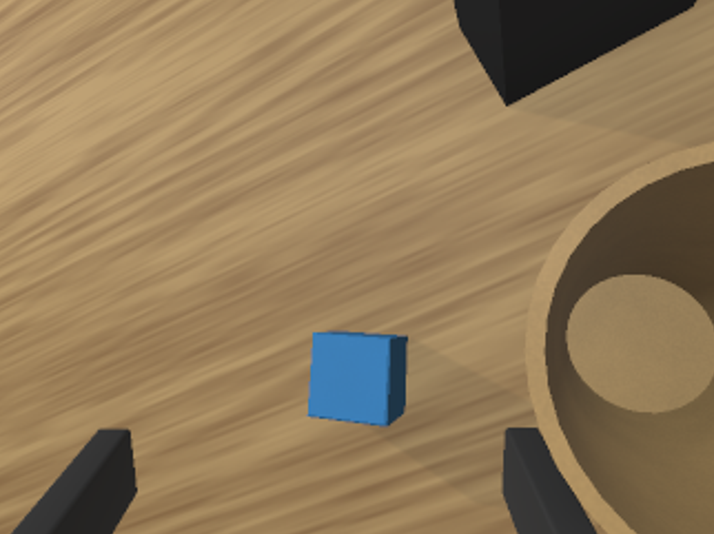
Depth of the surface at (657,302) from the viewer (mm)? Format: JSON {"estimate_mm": 160}
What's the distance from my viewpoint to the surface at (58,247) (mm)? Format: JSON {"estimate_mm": 242}
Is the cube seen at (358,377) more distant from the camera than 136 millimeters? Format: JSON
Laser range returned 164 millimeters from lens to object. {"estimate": true}
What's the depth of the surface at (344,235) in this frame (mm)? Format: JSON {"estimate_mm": 198}
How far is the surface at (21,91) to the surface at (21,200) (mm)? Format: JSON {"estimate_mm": 62}
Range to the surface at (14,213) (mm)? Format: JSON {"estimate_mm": 254}
